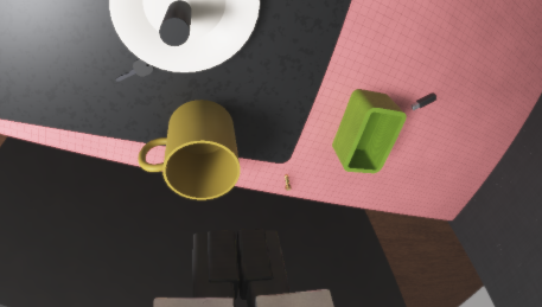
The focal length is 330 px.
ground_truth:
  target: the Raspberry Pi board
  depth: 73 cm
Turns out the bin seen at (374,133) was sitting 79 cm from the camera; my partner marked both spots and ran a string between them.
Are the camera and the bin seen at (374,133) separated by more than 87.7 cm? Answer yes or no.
No.
